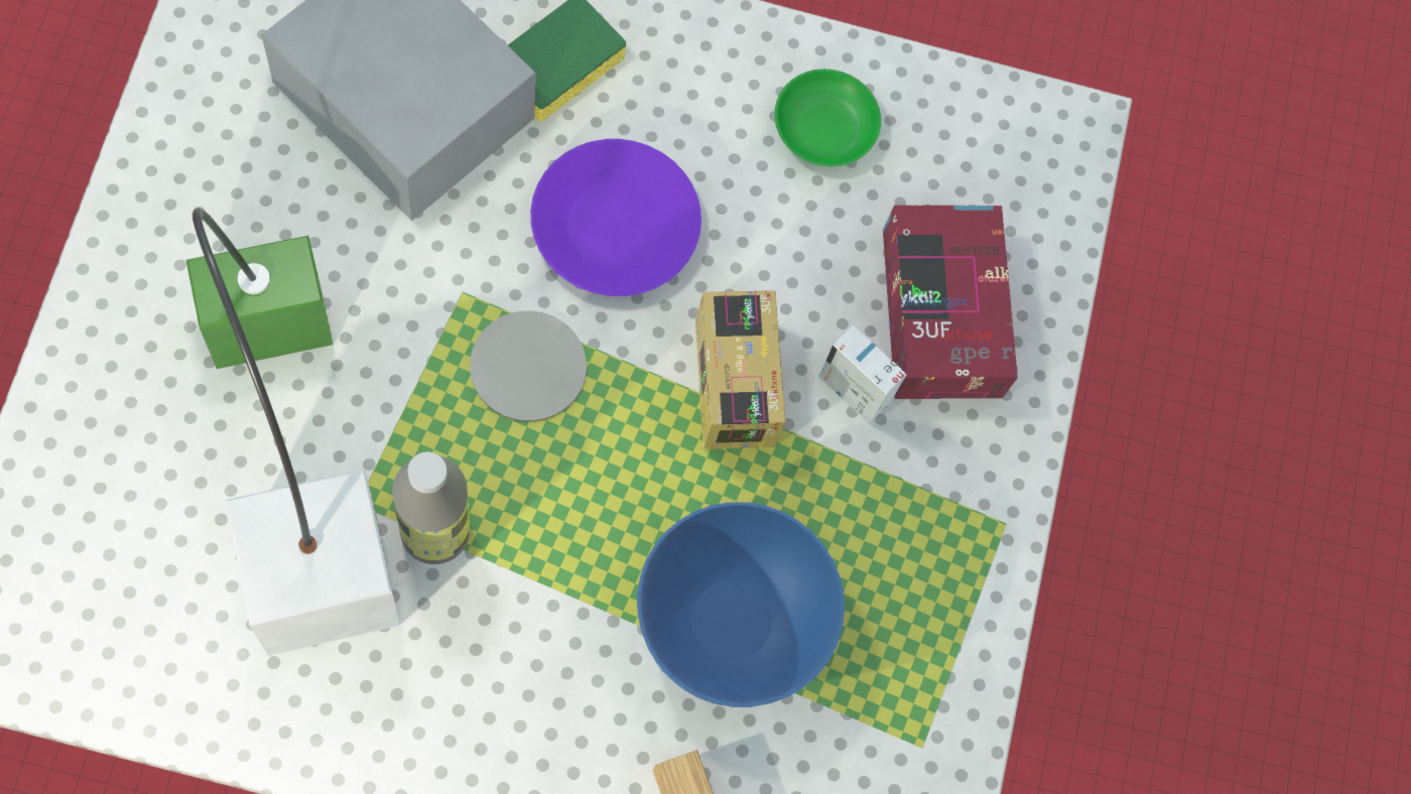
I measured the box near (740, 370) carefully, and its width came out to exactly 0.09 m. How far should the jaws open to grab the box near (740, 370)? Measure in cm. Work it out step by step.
True size ~ 9.0 cm (as stated)
There's nothing to calculate: the width is 9.0 cm.
